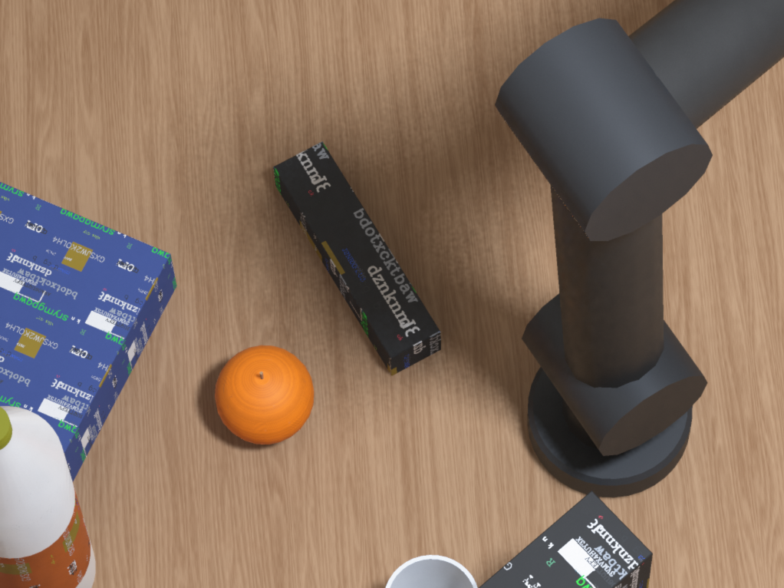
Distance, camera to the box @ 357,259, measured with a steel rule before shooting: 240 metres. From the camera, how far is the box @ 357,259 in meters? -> About 2.85 metres, going by the photo. Is 240 metres a typo?
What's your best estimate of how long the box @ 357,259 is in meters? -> 0.19 metres
